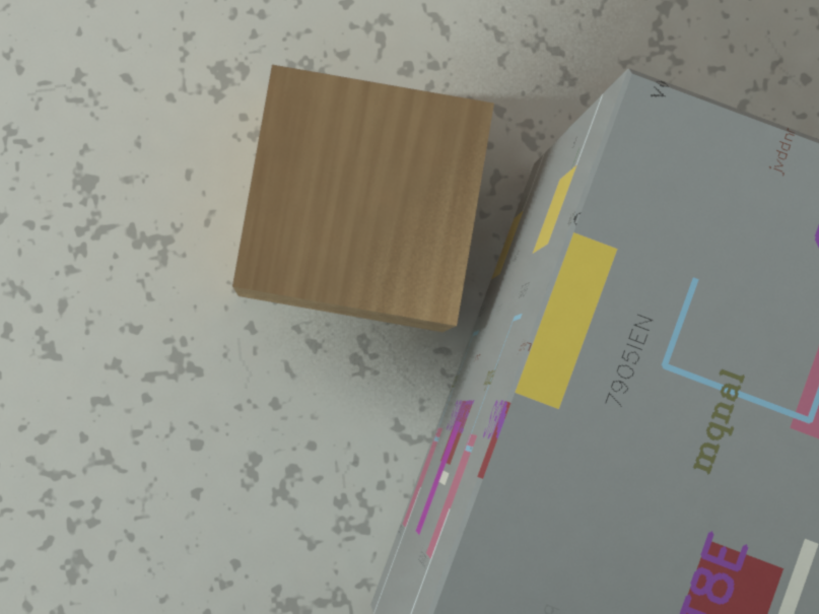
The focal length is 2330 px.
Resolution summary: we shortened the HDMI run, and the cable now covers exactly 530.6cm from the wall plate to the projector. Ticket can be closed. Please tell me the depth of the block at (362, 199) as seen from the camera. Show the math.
True size ≈ 4.6 cm
Endpoints: (252, 179), (474, 218)
Apparent size = √((474 − 252)² + (218 − 179)²) = 225 px
Depth = focal length × true size ÷ apparent size = 2330 × 4.6 ÷ 225 = 47.6 cm
